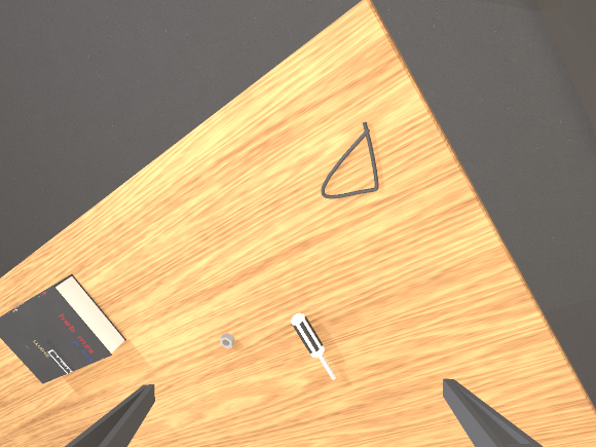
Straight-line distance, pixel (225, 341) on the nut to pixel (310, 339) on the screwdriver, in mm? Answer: Close to 127 millimeters.
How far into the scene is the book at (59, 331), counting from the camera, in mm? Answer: The camera is 565 millimeters from the book at (59, 331).
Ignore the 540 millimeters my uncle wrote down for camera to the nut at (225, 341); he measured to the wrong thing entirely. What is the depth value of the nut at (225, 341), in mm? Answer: Roughly 523 millimeters.
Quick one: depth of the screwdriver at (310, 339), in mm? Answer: It's 462 millimeters away.
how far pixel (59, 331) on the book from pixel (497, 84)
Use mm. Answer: Close to 1089 millimeters.
